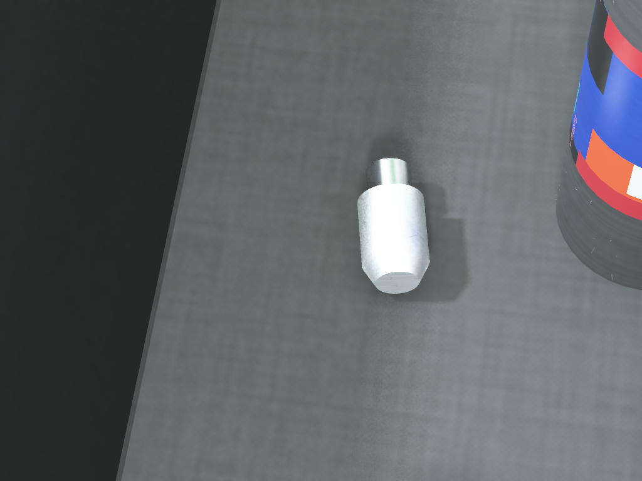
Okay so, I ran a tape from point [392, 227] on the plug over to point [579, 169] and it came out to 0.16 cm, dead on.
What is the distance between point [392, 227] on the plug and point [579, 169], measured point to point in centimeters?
Roughly 6 cm. The 0.16 cm figure must have the wrong number or unit.
